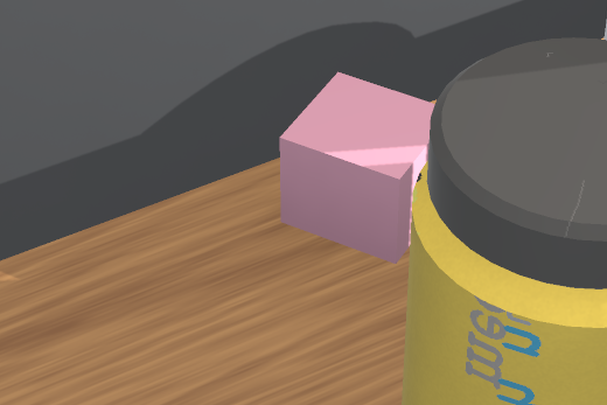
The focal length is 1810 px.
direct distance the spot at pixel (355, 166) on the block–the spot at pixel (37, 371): 8.7 cm
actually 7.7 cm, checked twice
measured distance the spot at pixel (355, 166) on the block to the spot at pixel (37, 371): 7.7 cm
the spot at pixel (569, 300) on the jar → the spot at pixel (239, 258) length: 12.3 cm
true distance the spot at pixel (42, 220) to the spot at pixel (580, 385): 56.1 cm
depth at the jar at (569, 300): 27.6 cm
